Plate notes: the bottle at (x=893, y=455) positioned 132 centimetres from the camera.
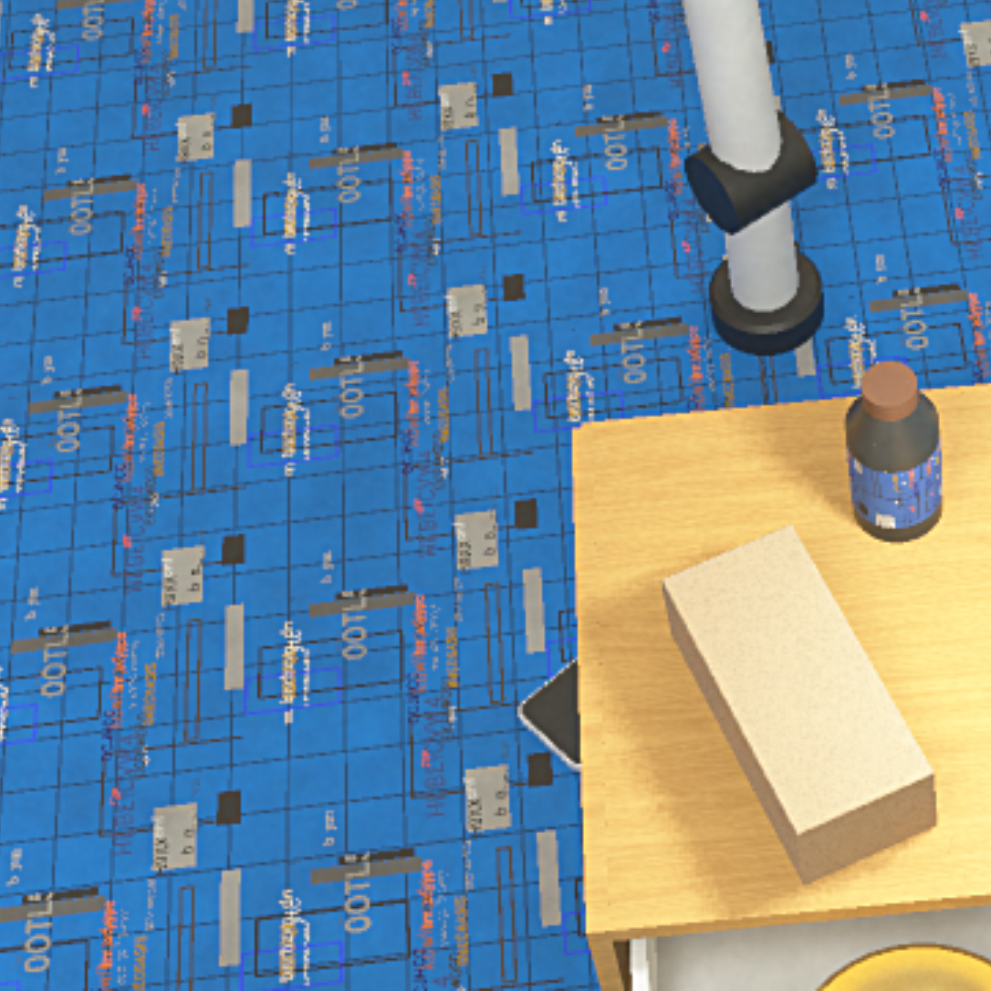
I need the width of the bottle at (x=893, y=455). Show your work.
Depth ~ 132.0 cm (your figure)
Opposite edges: (847, 454), (940, 449)
Apparent span = sqrt((940 - 847)**2 + (454 - 449)**2) = 93 px
Focal length ~ 3050 px
True span = depth * apparent span / focal length = 132.0 * 93 / 3050 = 4.0 cm
